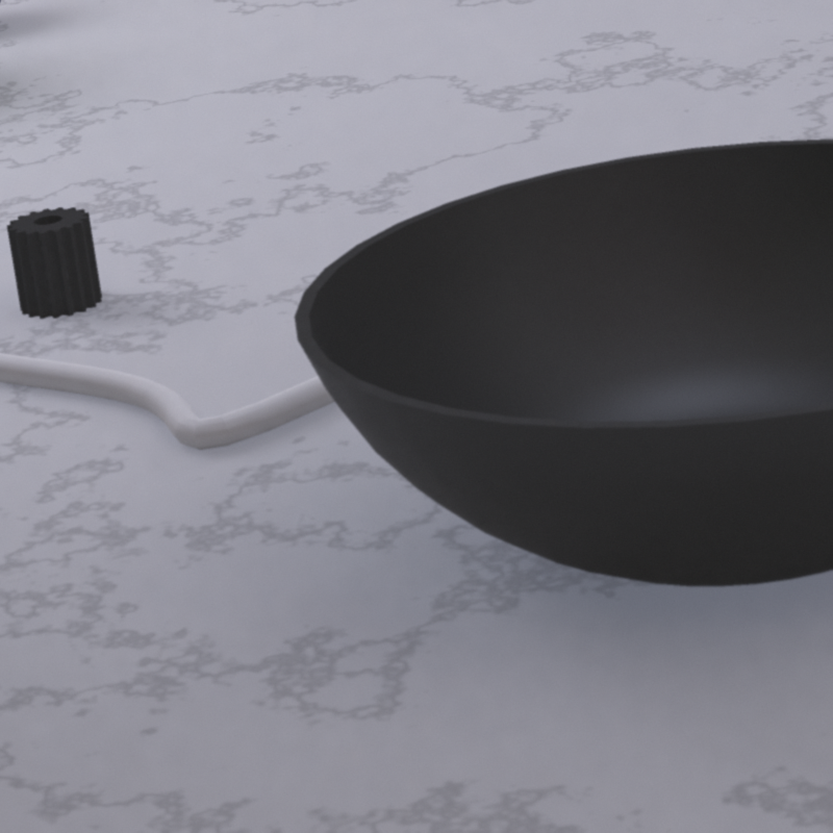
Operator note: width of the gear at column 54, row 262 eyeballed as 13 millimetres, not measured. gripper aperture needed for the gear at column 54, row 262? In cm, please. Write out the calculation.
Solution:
Distance ≈ 93.1 cm
Opposite edges: (13, 269), (94, 256)
Size in the image = √((94 − 13)² + (269 − 256)²) = 82 px
Focal length ≈ 3660 px
Real size = distance × size in the image ÷ focal length = 93.1 × 82 ÷ 3660 = 2.1 cm
